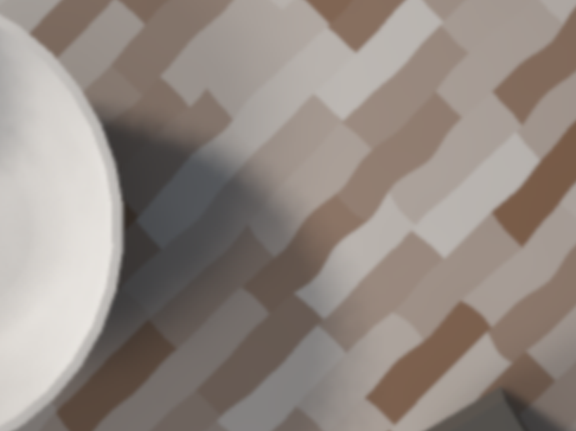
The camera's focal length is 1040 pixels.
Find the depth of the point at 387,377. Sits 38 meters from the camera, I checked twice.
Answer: It looks closer to 0.325 meters, so I'd double-check that 38 meters.
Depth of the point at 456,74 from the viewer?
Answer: Around 0.324 meters.
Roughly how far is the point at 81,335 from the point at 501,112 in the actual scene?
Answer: Around 0.143 meters.
